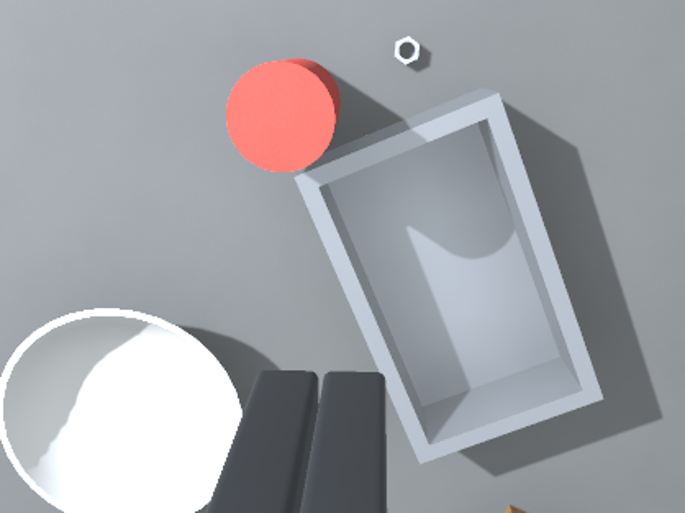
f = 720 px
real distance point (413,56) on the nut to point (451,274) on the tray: 10 centimetres
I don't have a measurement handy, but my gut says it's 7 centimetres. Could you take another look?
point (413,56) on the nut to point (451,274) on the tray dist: 10 centimetres
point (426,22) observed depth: 29 centimetres
